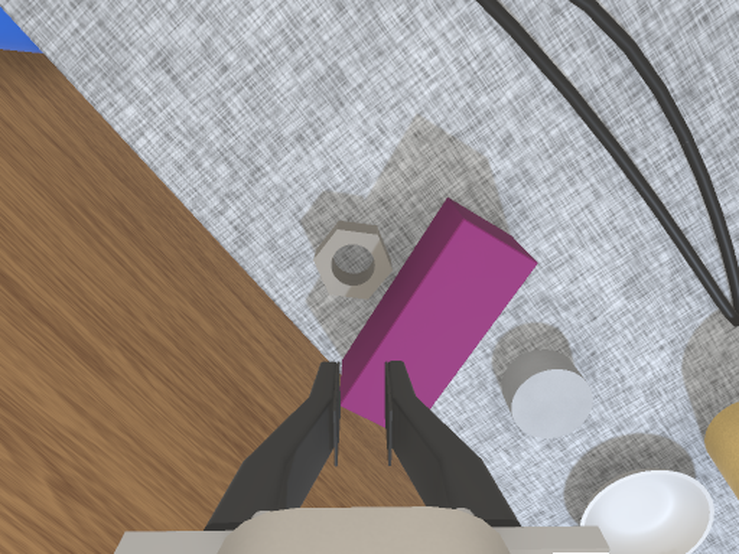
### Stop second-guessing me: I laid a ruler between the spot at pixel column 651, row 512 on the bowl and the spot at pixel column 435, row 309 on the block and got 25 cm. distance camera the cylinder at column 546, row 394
31.1 cm.

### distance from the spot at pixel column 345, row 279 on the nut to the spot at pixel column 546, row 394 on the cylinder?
13.8 cm.

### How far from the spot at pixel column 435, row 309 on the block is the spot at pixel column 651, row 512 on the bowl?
25 cm.

